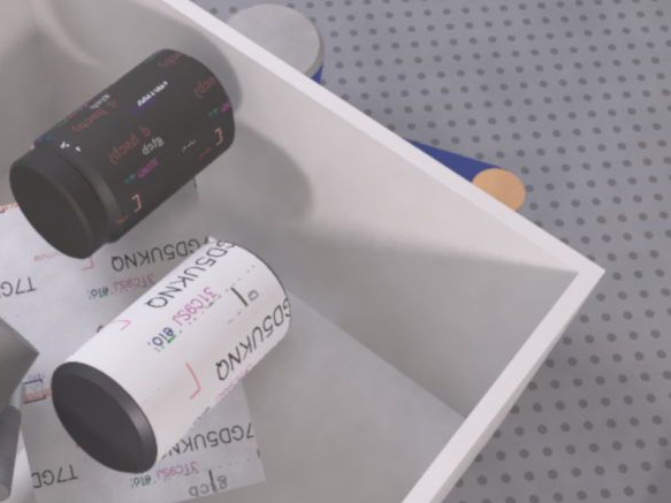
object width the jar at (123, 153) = 65 mm
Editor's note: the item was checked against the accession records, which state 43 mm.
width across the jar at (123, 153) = 43 mm
